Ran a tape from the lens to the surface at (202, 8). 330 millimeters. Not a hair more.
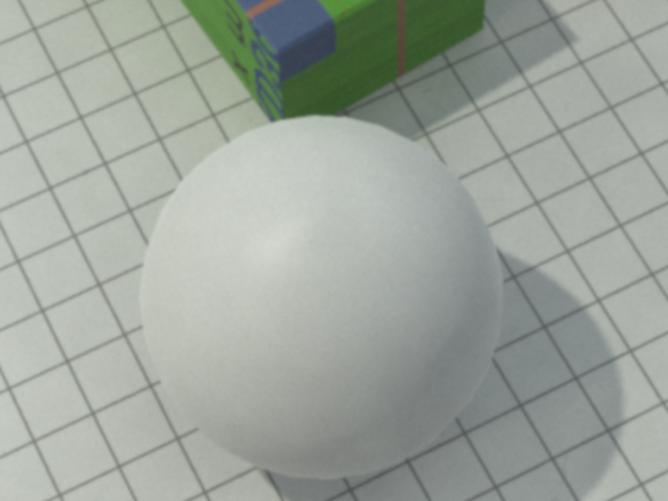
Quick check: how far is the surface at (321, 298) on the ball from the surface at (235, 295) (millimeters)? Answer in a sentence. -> Measured in 3D, the distance from the surface at (321, 298) on the ball to the surface at (235, 295) is 12 millimeters.
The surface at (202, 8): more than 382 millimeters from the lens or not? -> no
